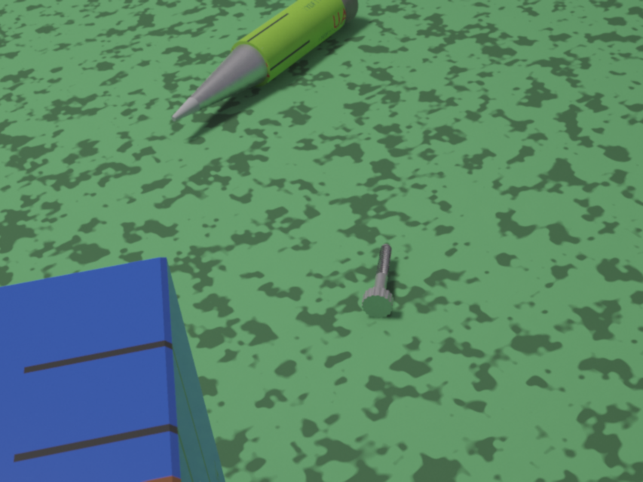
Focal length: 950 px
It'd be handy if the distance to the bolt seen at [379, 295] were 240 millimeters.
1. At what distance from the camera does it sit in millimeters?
218 millimeters
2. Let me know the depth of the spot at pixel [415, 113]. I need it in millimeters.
293 millimeters
